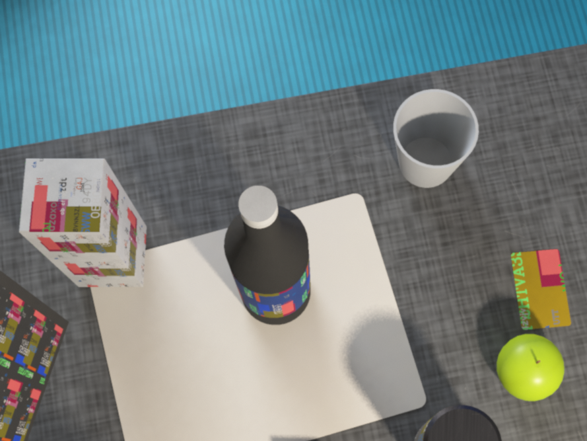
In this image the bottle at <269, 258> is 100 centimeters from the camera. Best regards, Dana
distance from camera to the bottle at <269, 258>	100 centimeters
